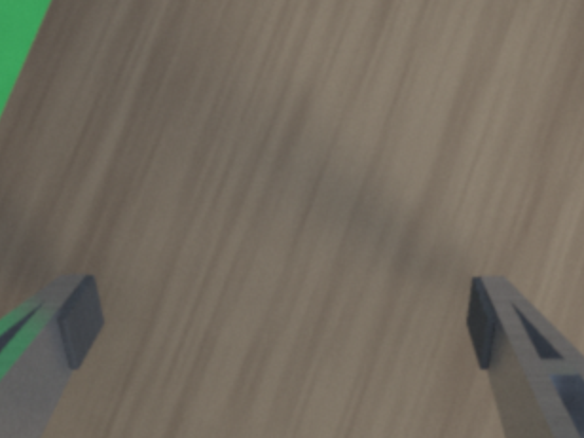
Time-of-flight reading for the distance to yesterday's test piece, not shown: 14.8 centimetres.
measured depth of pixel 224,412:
12.8 centimetres
